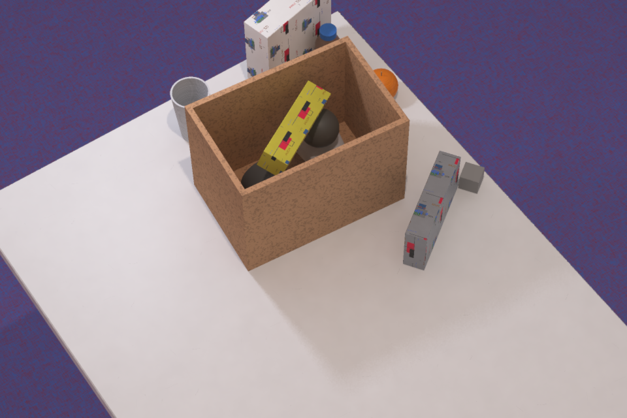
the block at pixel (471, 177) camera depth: 8.9 ft
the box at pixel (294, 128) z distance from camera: 8.4 ft
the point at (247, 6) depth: 13.4 ft
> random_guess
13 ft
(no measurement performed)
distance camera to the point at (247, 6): 13.4 ft
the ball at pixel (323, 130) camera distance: 8.7 ft
